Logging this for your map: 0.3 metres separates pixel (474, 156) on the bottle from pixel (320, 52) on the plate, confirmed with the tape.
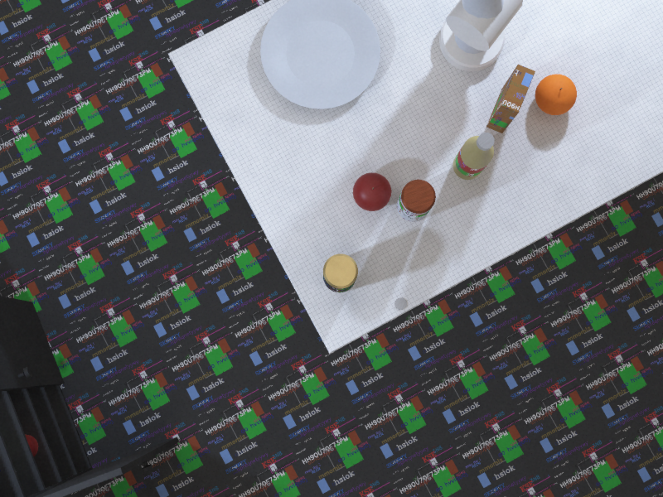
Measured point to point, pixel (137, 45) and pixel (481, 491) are 1.2 metres apart.
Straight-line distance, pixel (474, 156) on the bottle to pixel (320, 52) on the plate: 0.3 metres.
